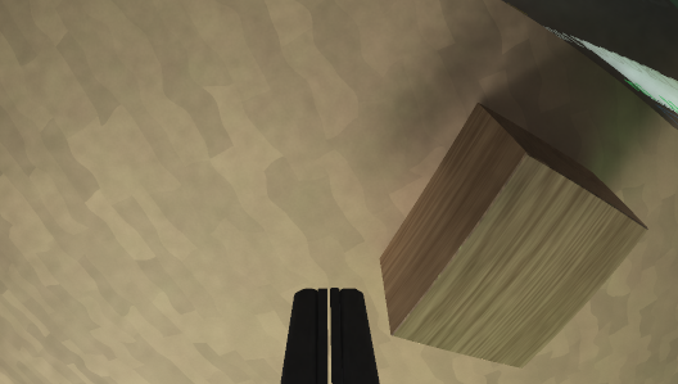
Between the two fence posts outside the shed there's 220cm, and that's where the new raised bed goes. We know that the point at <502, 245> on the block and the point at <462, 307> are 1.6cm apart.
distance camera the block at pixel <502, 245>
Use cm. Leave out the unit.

7.3

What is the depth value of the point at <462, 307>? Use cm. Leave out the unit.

8

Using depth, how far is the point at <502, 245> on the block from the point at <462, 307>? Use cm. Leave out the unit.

1.6

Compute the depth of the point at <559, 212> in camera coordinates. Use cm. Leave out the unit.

7

